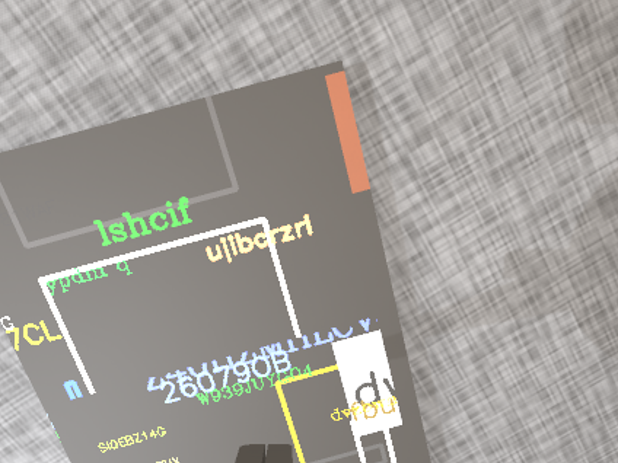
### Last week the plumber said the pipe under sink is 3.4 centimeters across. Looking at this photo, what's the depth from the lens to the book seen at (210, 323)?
13.8 centimeters

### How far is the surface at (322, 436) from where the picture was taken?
14.4 centimeters

